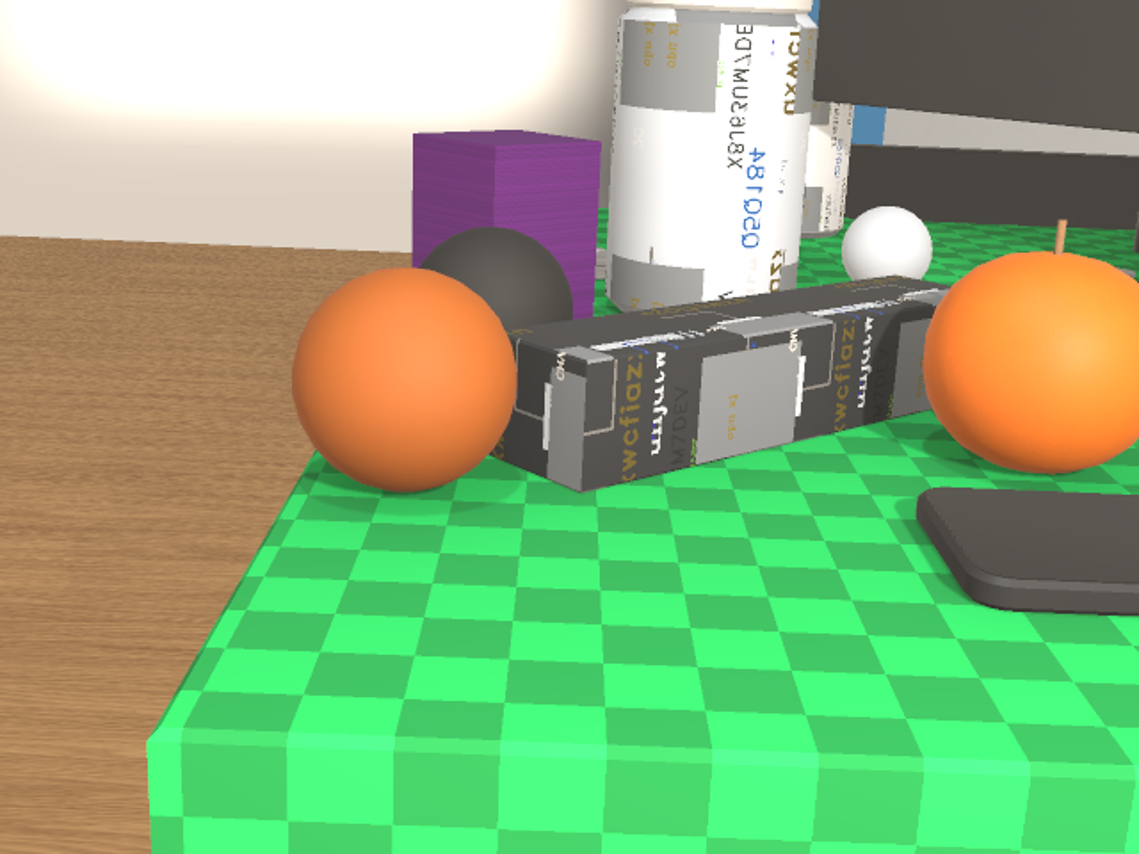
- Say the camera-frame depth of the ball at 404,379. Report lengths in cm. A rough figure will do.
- Looks like 37 cm.
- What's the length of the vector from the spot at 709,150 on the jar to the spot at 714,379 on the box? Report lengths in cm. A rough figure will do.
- 20 cm
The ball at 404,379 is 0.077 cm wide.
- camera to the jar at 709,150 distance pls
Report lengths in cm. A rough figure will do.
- Roughly 60 cm.
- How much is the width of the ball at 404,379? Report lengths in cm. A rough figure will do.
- I think there's been a mix-up: it looks like 6 cm, not 0.077 cm.
